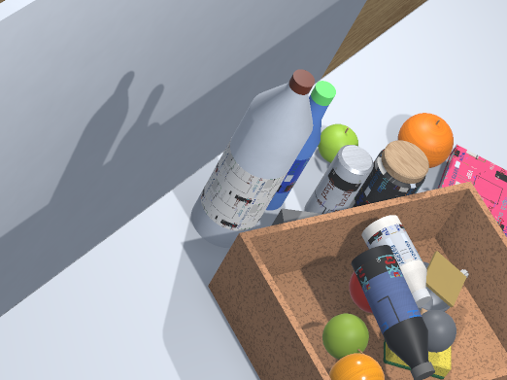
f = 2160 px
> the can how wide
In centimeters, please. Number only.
5
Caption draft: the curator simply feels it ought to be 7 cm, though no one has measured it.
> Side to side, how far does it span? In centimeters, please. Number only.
5
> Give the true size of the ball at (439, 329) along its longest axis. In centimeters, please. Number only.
5
